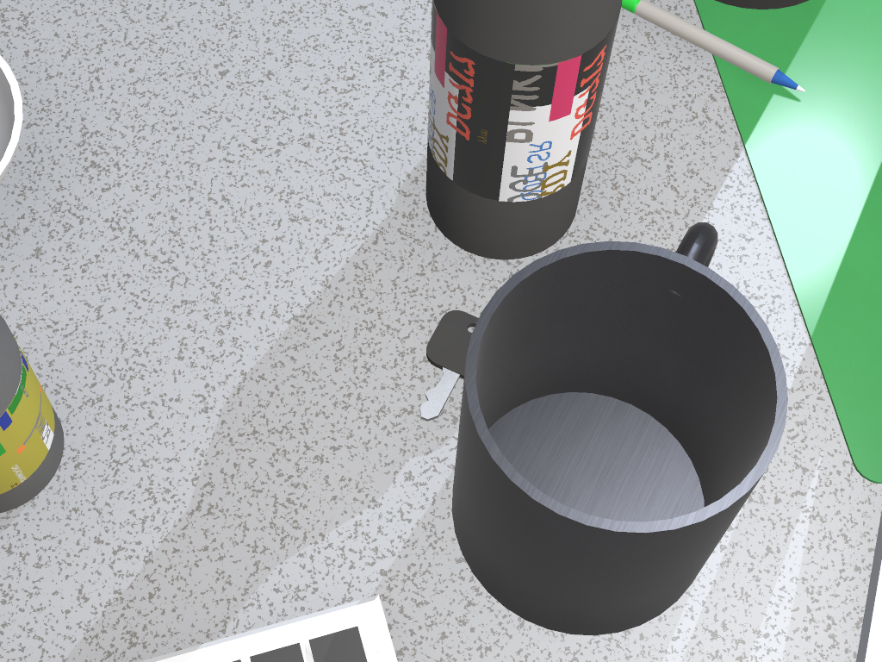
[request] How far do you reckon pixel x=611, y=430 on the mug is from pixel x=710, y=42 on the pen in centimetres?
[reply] 18.2
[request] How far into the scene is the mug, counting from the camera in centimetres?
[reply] 46.8
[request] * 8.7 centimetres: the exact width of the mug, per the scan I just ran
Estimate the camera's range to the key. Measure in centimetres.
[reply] 47.8
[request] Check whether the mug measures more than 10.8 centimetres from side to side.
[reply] no
